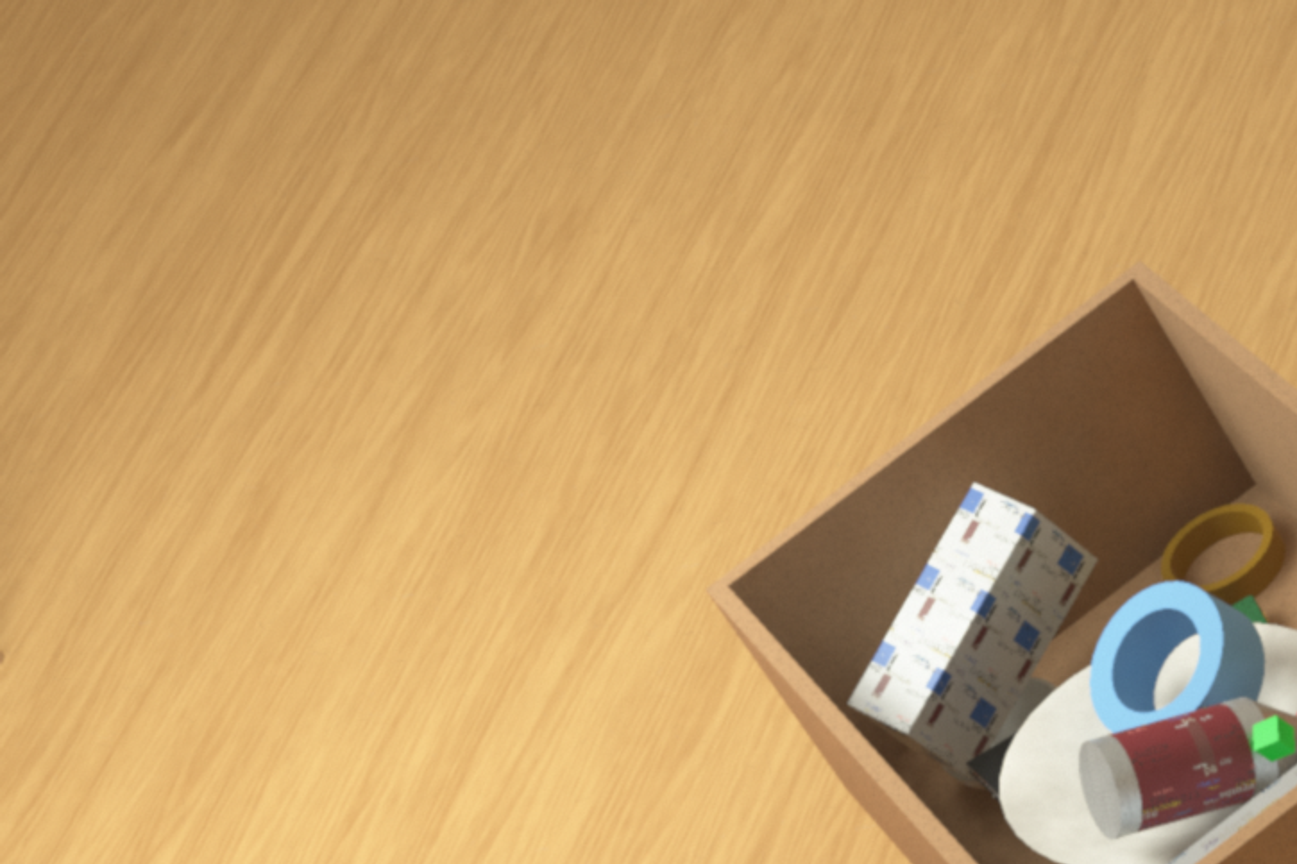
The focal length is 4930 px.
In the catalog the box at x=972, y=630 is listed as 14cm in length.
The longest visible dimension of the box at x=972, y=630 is 14cm.
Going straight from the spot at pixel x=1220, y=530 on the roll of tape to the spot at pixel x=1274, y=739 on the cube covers 35cm.
